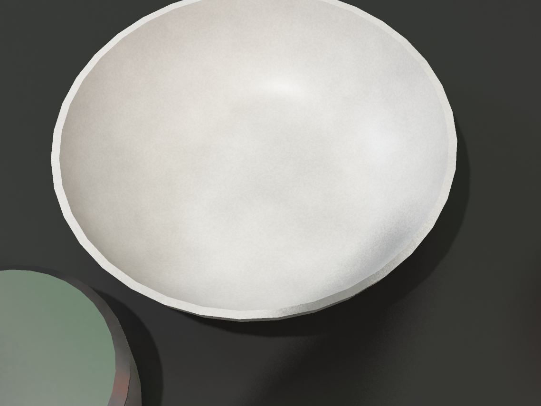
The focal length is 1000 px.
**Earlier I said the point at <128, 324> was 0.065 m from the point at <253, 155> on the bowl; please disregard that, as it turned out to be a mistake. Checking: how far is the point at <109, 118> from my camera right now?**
0.393 m

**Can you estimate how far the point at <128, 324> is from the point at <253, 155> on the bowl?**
0.085 m

